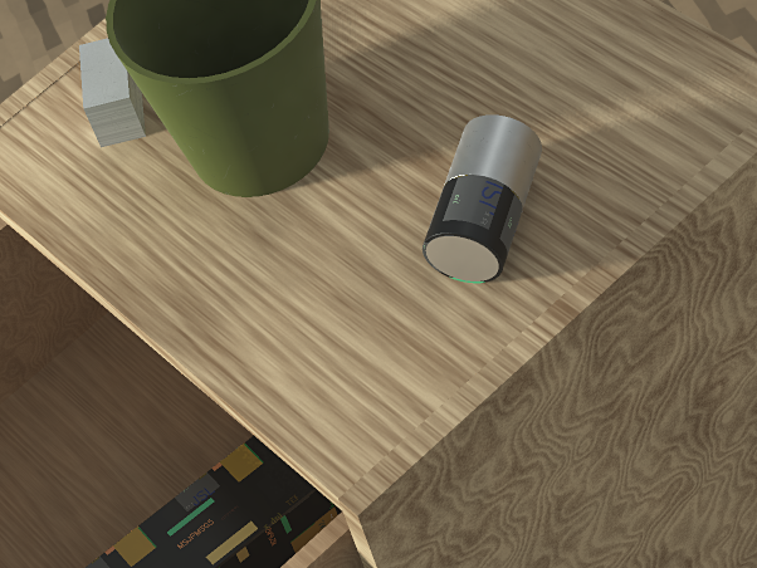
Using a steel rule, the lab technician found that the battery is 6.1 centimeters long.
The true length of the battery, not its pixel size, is 6.1 centimeters.
